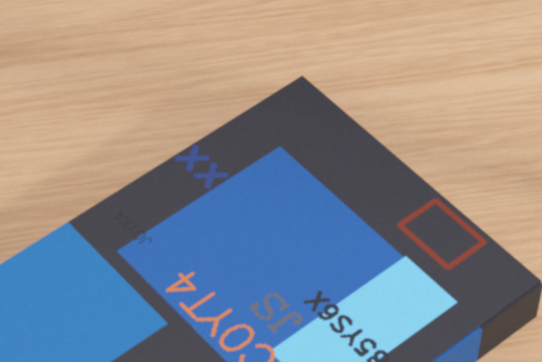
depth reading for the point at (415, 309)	55.8 cm.
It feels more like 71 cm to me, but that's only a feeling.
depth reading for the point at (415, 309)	55.8 cm.
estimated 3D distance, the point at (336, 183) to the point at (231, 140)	4 cm.
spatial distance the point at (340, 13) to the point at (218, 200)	11.6 cm.
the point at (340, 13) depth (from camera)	66.8 cm.
